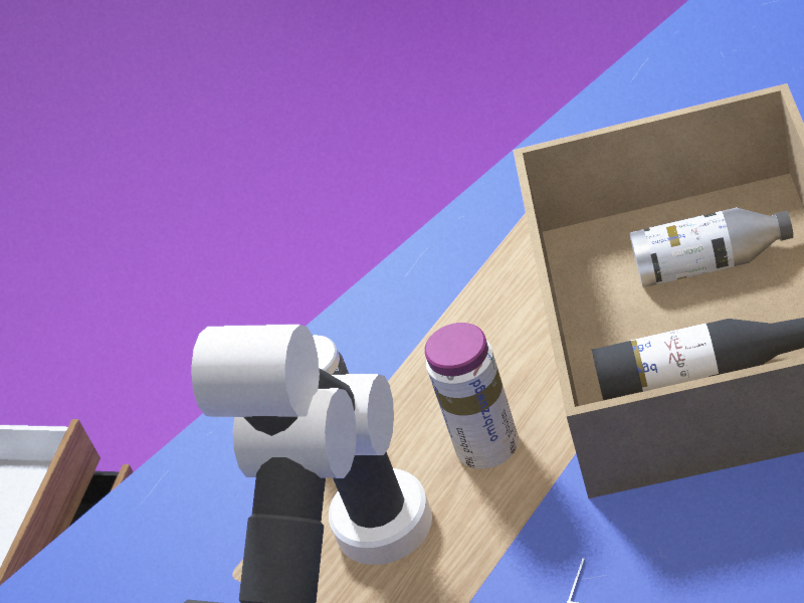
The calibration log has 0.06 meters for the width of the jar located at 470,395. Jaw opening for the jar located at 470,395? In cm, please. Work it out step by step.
Physical span = 6.0 cm (as stated)
So the width is 6.0 cm.
